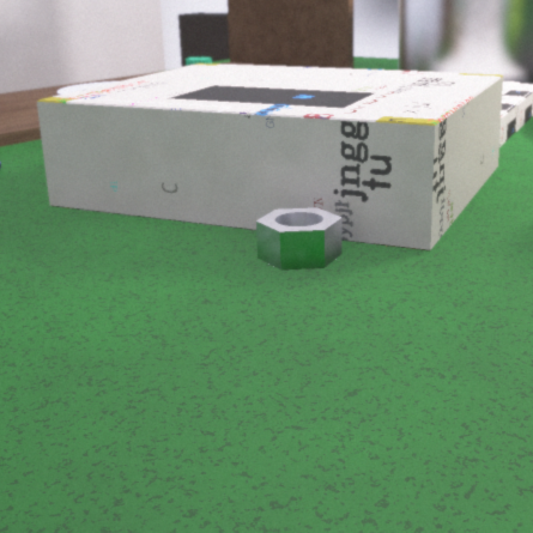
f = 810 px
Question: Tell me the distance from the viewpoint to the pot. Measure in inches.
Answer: The distance between the lens and the pot is 27.3 inches.

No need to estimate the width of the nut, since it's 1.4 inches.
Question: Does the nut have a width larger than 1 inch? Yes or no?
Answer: yes

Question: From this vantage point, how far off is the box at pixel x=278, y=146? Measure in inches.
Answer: The box at pixel x=278, y=146 is at a depth of 14.2 inches.

